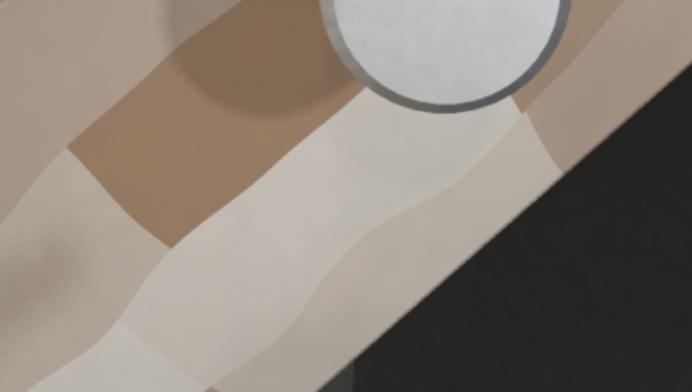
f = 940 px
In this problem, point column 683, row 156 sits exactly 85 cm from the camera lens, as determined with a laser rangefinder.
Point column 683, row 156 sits 85 cm from the camera.
